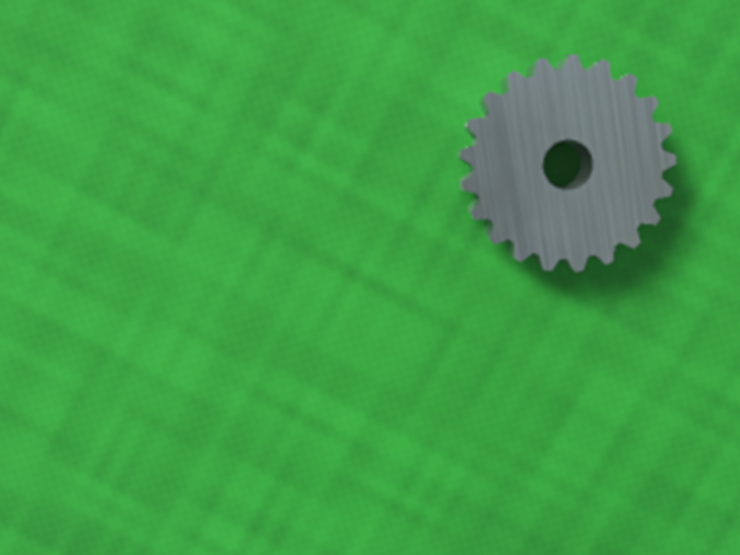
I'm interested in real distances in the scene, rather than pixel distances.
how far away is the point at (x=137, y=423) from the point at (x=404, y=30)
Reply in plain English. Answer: Approximately 9.5 cm.
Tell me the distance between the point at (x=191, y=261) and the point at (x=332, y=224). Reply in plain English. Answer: Around 2.9 cm.
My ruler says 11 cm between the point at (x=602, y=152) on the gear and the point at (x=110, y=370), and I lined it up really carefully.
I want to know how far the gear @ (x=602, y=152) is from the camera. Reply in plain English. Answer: It's 13.7 cm away.
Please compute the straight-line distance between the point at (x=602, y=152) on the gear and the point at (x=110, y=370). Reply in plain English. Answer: It comes to 11 cm.
